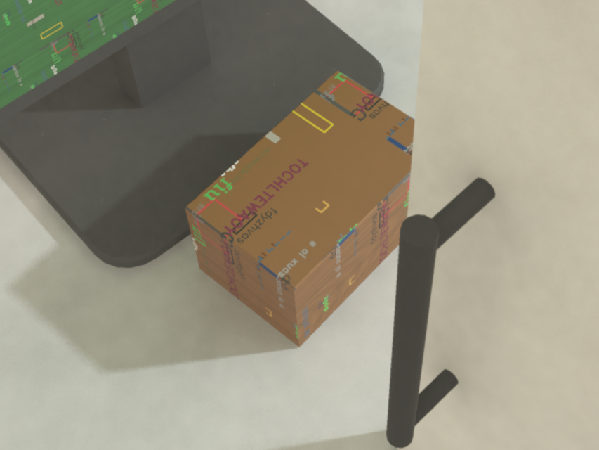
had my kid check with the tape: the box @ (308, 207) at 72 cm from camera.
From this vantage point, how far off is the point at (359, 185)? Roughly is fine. 73 cm
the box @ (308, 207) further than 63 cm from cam yes
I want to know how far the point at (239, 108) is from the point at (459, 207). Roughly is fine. 48 cm
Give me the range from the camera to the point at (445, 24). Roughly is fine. 37 cm
